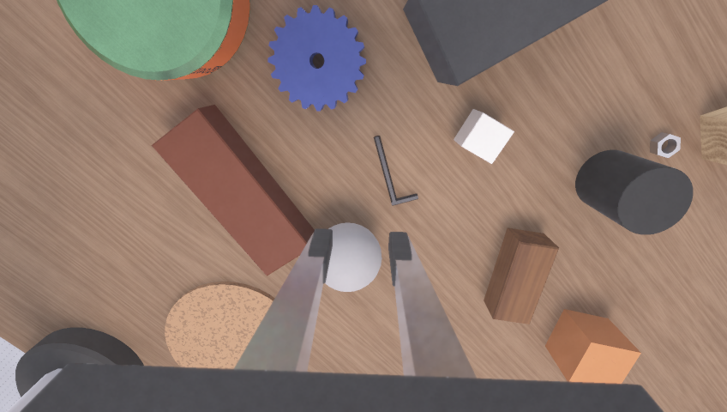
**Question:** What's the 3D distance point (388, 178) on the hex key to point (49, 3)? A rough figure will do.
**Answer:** roughly 21 cm

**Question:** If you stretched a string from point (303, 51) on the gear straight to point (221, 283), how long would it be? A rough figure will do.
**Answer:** roughly 17 cm

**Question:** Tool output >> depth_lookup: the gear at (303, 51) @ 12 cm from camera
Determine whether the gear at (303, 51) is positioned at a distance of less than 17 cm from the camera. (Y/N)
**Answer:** Y

